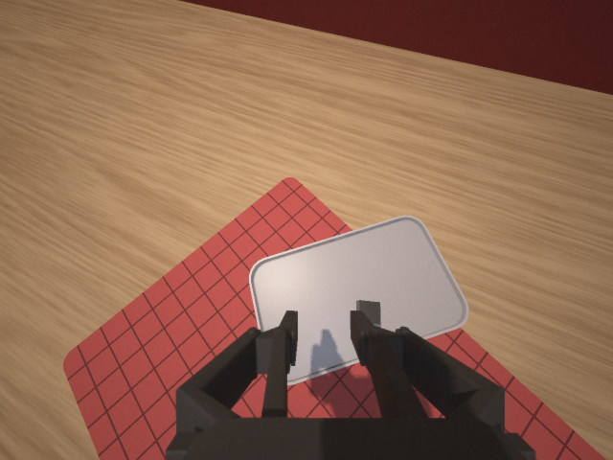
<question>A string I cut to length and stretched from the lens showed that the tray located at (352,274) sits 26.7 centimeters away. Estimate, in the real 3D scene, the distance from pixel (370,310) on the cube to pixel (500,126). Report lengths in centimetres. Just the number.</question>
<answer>35.9</answer>
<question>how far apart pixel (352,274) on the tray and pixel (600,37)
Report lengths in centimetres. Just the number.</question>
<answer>48.7</answer>
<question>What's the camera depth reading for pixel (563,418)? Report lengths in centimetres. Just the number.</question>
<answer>21.1</answer>
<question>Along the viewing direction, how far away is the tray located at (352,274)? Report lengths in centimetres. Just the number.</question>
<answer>26.7</answer>
